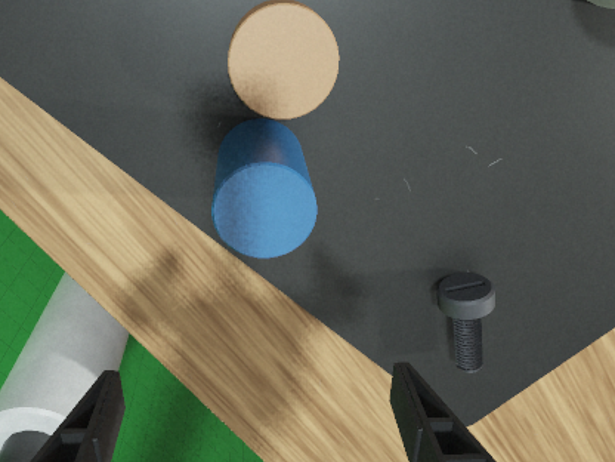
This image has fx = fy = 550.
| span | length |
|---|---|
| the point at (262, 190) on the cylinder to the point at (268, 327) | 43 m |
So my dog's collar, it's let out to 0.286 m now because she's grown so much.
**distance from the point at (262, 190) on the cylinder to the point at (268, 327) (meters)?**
43 m can't be right. It looks like about 0.165 m.

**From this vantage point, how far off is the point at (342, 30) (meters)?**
0.318 m

